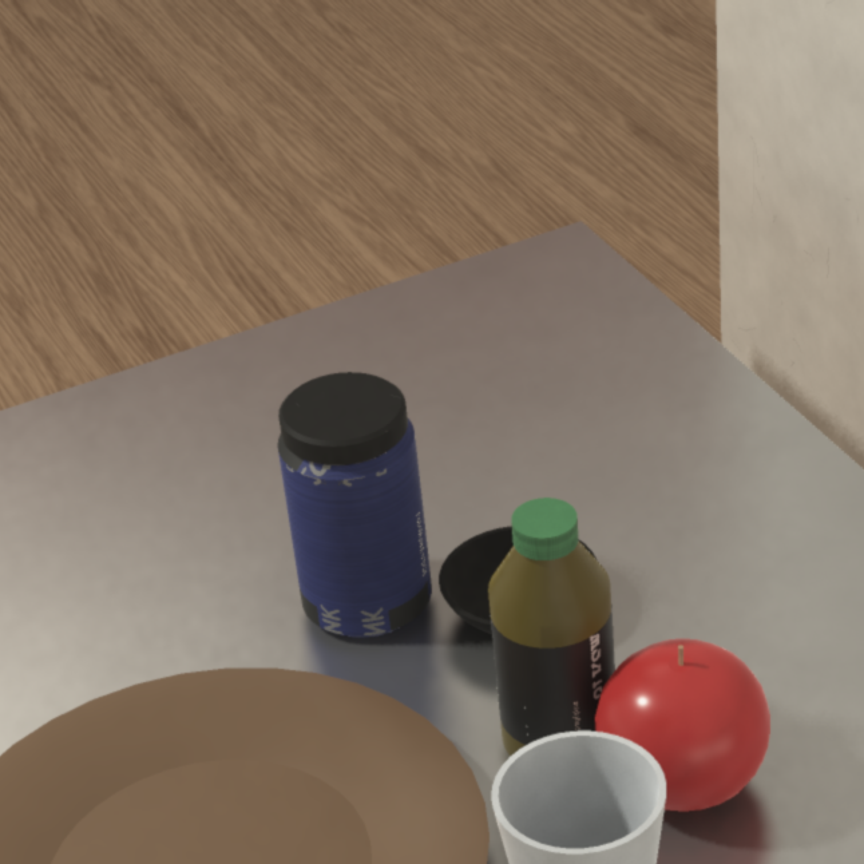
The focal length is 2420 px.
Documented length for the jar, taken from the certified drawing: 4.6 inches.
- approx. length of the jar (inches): 4.6
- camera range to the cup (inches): 36.5
